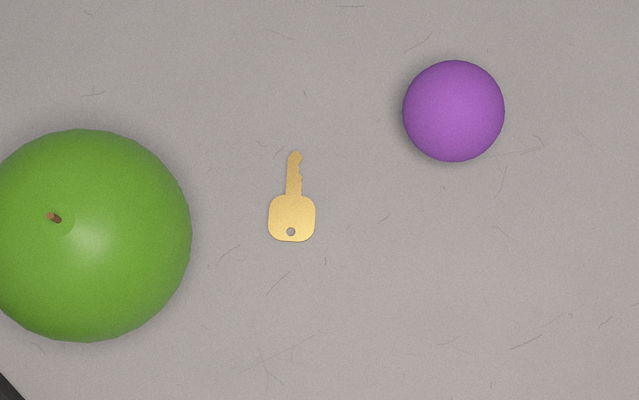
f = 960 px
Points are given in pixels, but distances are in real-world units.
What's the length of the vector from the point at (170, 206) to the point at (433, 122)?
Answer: 110 mm
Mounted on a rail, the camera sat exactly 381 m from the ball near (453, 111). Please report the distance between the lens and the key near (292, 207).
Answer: It's roughly 414 mm from the lens.
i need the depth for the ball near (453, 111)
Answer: Roughly 381 mm. The 381 m figure must have the wrong number or unit.
